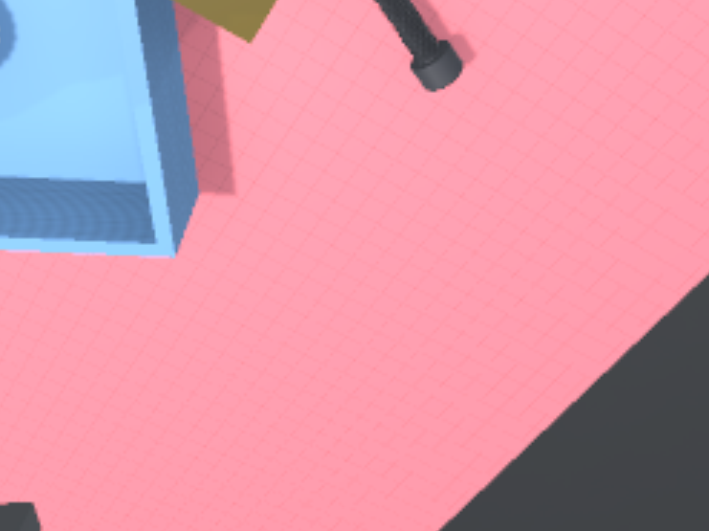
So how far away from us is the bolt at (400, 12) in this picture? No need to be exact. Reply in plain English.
That's 41 cm.
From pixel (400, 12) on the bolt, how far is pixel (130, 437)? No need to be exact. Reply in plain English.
30 cm
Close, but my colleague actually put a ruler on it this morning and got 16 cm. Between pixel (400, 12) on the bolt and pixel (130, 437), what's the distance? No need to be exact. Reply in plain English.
16 cm
